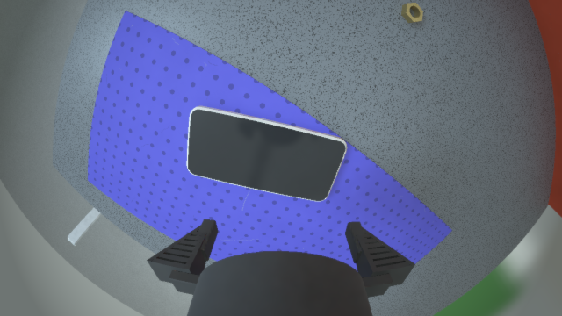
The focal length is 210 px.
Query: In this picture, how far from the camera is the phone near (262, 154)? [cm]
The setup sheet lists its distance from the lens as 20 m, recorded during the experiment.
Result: That 20 m doesn't fit this picture. I'd estimate 19.8 cm.
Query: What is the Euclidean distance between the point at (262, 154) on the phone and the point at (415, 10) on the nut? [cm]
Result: Around 21.3 cm
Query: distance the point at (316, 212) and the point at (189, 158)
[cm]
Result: Around 15.6 cm
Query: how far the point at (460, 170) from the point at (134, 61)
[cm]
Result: Around 42.5 cm
